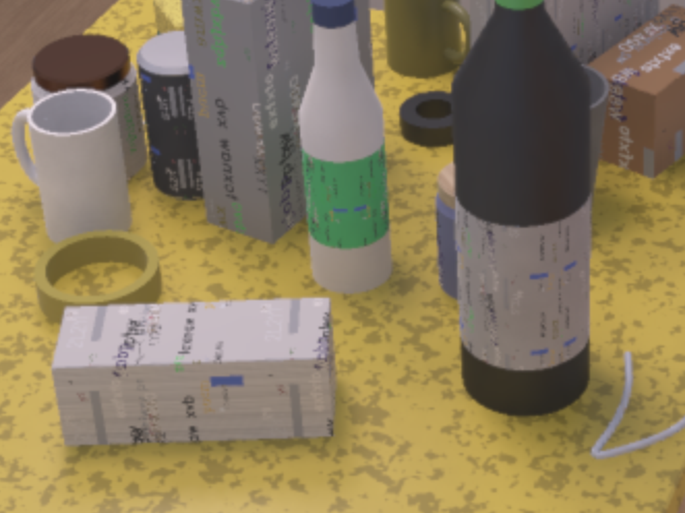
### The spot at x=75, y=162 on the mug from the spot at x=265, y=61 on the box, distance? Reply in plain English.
~17 cm

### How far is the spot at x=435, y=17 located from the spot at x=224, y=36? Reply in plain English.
Just about 30 cm.

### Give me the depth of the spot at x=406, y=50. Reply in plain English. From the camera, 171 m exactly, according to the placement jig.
I think there's been a mix-up: it looks like 171 cm, not 171 m.

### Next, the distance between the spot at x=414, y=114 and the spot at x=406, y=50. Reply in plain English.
That's roughly 10 cm.

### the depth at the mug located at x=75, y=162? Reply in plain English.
Around 150 cm.

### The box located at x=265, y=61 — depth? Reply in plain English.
Estimated at 145 cm.

